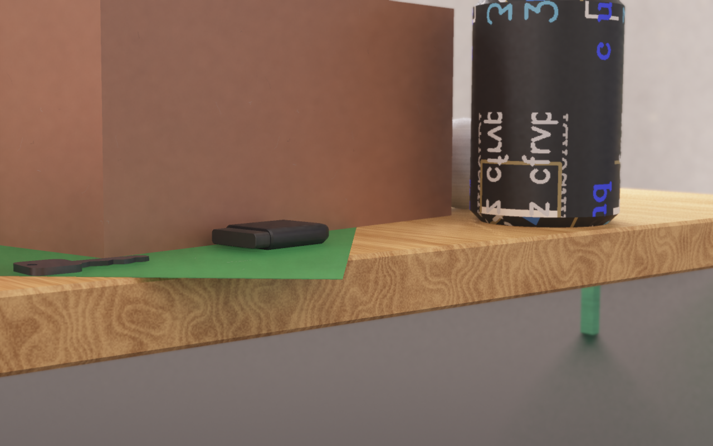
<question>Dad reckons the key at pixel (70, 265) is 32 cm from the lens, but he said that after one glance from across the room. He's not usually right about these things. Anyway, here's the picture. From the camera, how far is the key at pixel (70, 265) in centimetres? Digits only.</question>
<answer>43.7</answer>
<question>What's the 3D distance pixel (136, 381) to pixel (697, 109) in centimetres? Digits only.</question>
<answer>332.7</answer>
